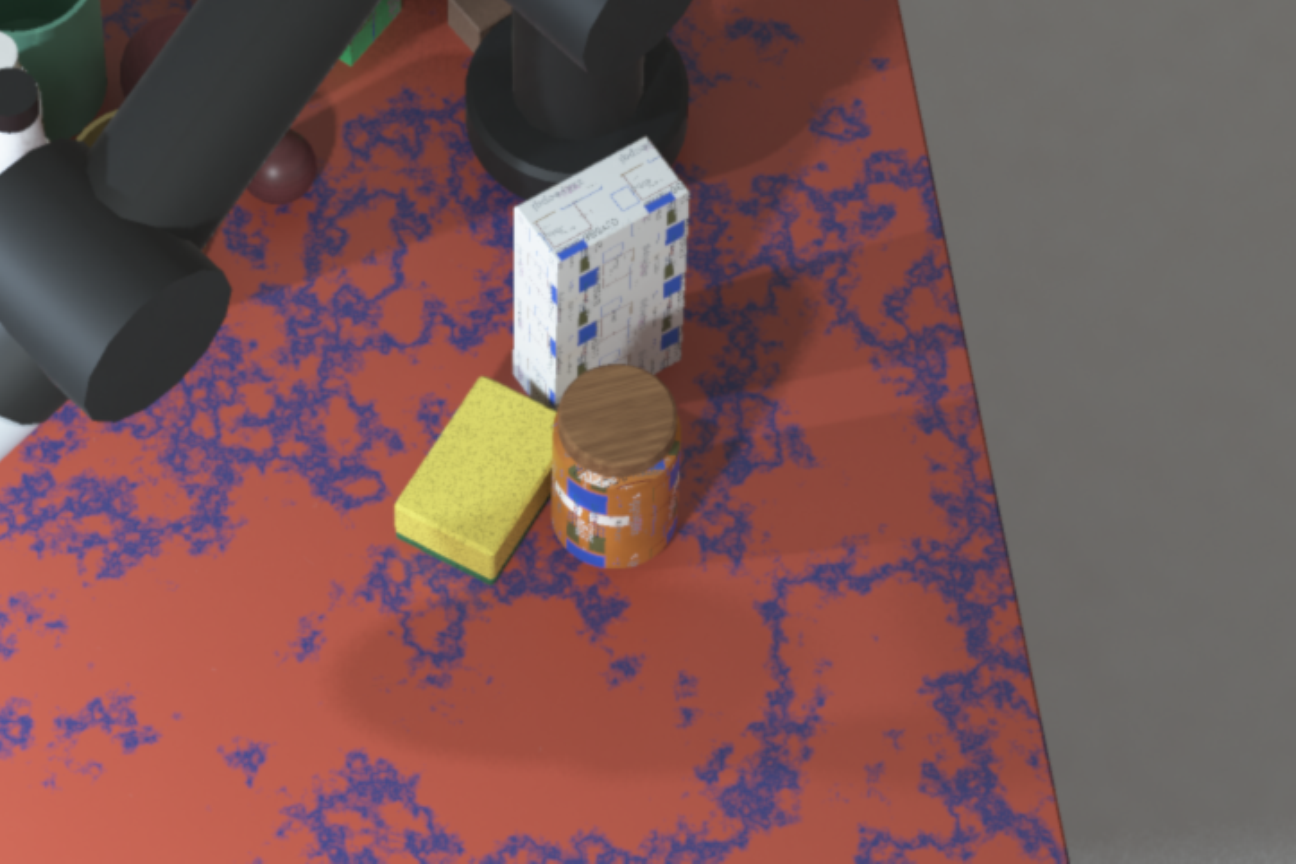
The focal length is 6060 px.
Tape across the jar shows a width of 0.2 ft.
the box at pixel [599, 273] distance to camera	9.7 ft
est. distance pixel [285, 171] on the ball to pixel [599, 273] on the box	0.7 ft
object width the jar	0.2 ft
